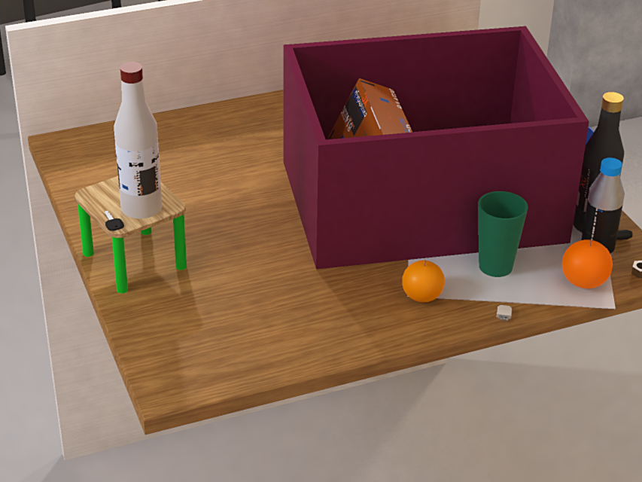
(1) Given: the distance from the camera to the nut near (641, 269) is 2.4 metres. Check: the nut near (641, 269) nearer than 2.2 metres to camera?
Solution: no
